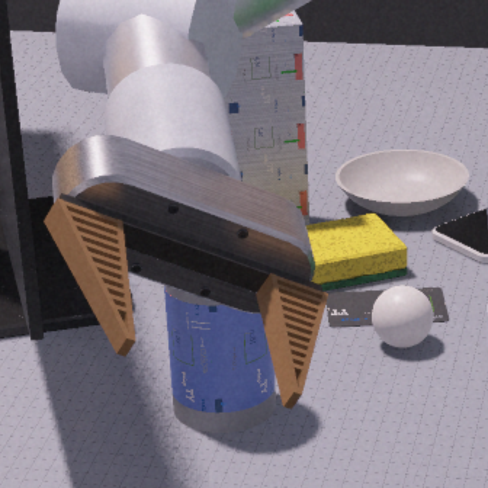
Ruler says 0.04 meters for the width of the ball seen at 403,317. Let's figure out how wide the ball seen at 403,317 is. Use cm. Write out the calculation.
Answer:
Actual size = 4.0 cm (from the question)
So the width is 4.0 cm.
